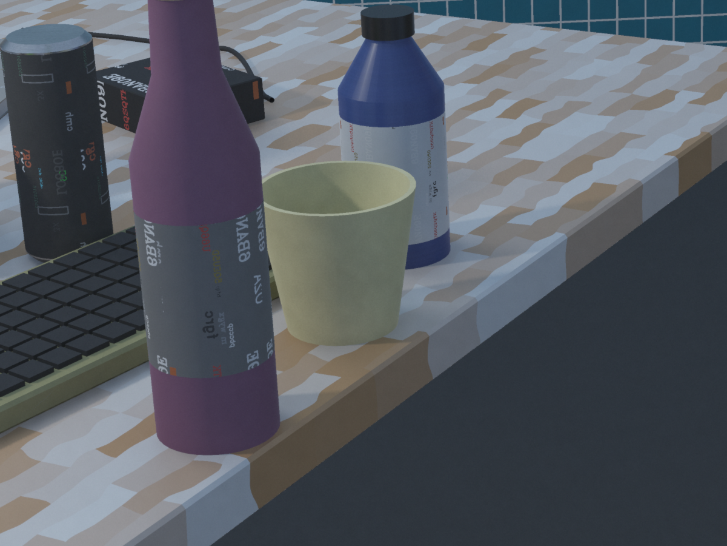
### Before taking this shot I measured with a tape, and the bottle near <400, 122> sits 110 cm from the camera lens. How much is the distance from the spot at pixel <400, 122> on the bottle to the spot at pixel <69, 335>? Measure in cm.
22 cm

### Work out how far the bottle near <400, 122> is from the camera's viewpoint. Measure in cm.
110 cm

